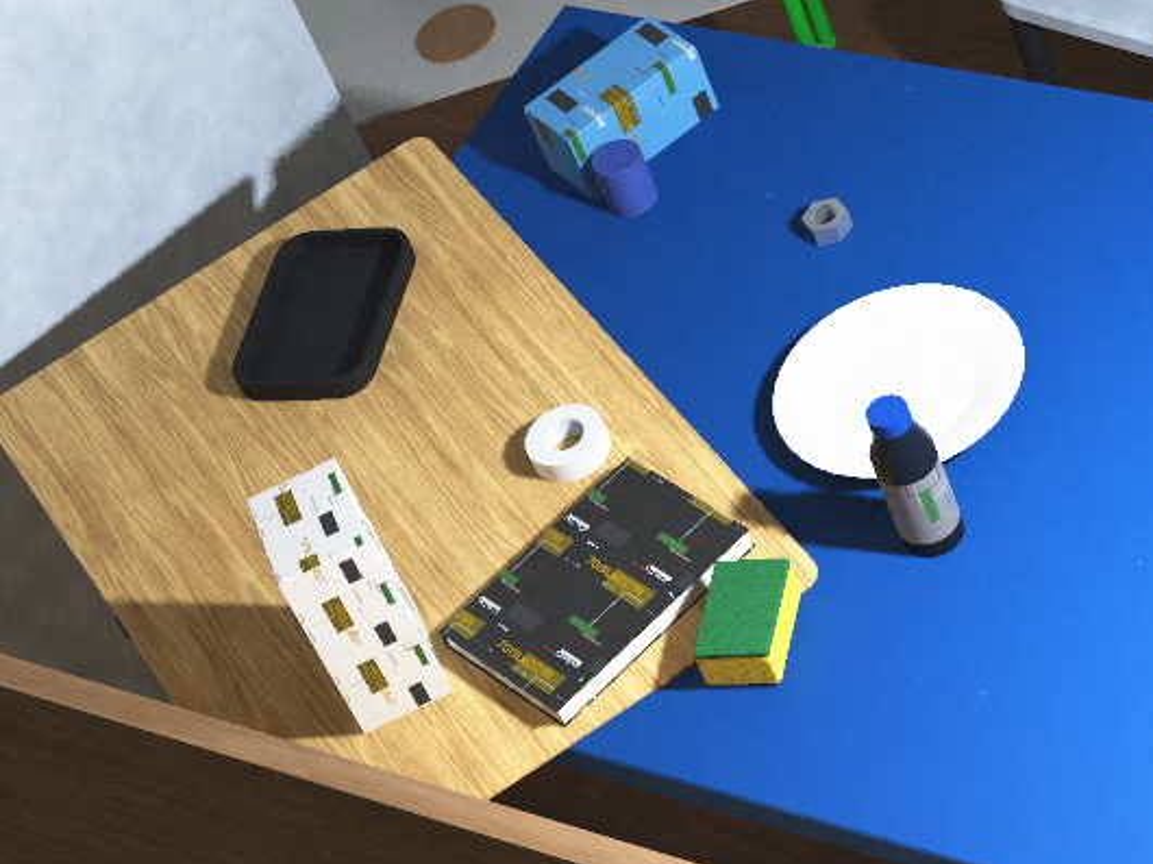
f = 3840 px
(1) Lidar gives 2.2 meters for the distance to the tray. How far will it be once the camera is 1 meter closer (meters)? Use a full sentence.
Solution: Going by the figure you gave, it's 1.2 meters.
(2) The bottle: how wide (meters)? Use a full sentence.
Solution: Edge to edge, the bottle spans 0.03 meters.
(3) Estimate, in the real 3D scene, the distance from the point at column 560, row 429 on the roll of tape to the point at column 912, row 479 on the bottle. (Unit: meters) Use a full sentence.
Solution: Going straight from the point at column 560, row 429 on the roll of tape to the point at column 912, row 479 on the bottle covers 0.25 meters.
